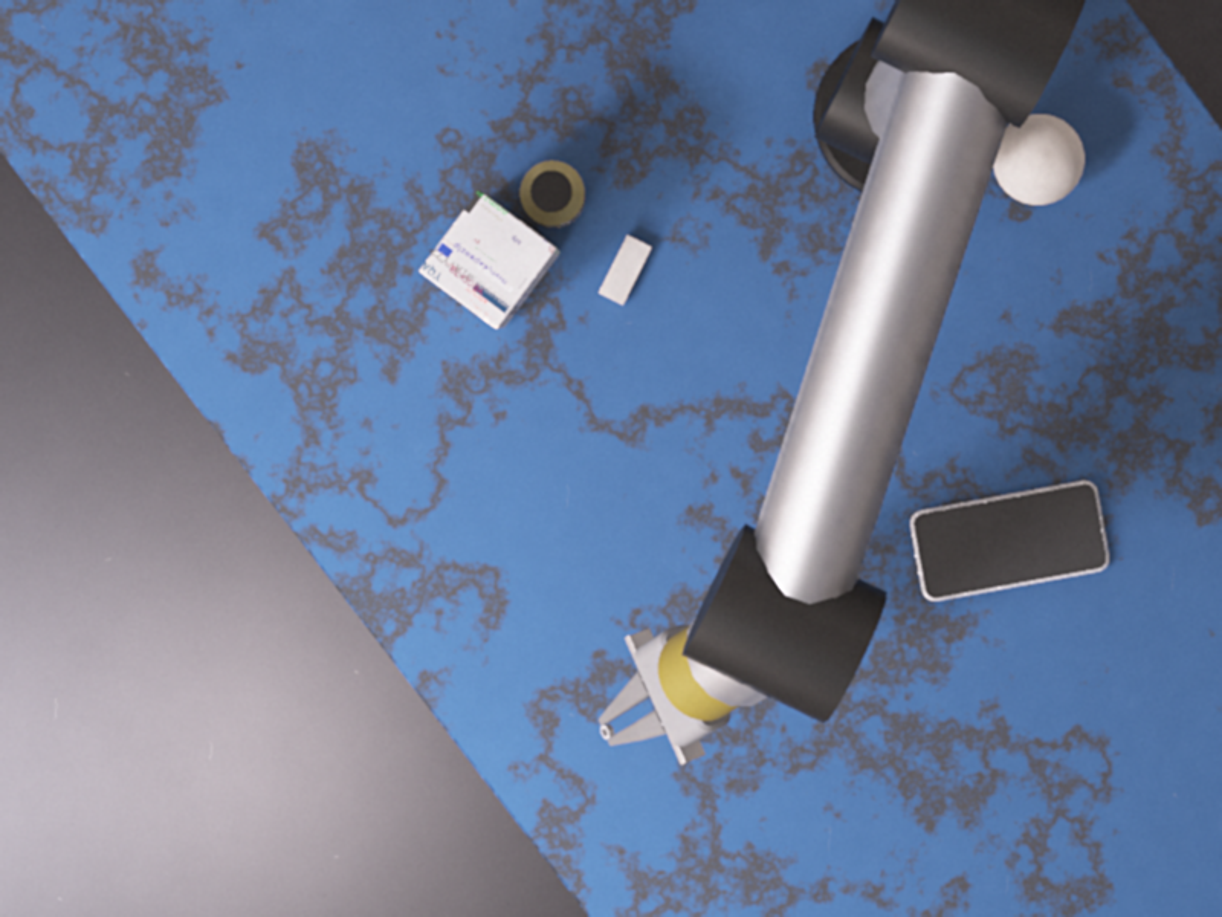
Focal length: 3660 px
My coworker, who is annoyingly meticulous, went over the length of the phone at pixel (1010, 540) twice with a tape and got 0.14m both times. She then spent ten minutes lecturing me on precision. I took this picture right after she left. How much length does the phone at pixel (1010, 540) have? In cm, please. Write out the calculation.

Physical size ≈ 14.0 cm (given)
There's nothing to calculate: the length is 14.0 cm.
